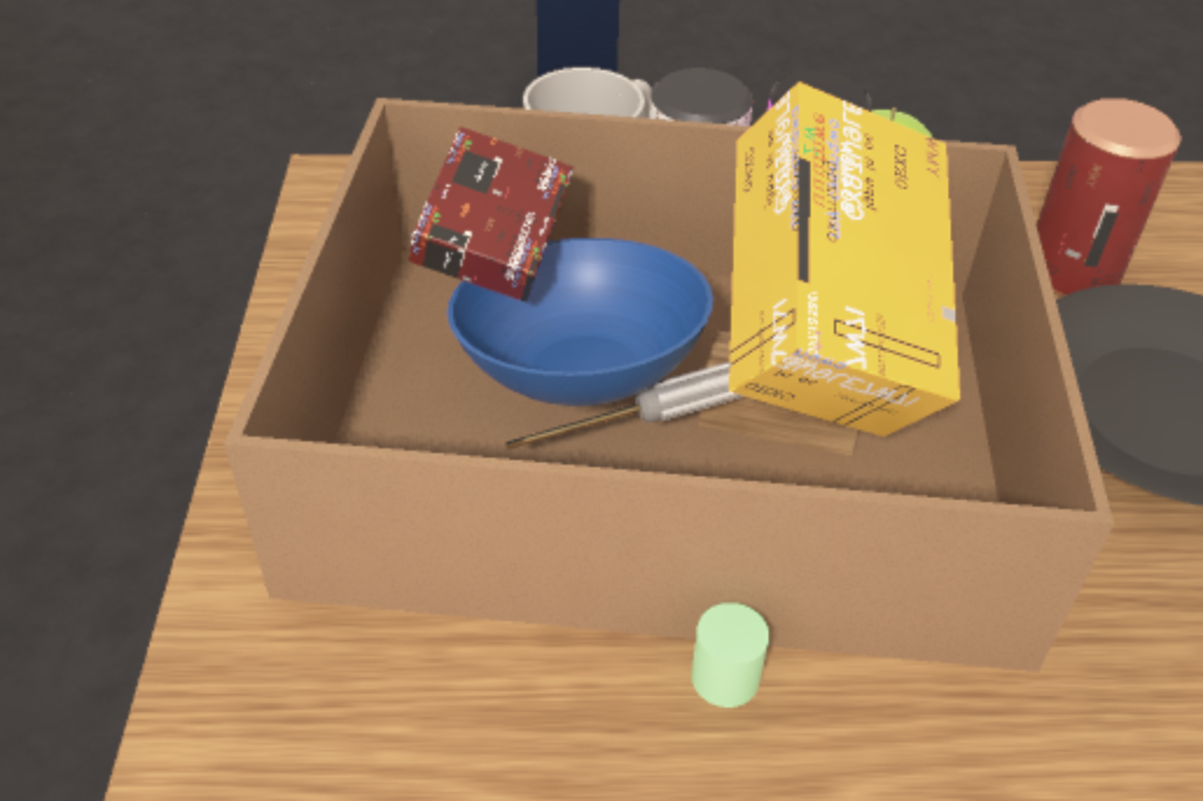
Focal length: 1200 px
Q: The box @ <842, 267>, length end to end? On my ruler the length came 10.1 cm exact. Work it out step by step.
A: Real span = 10.1 cm, as given
So the length is 10.1 cm.
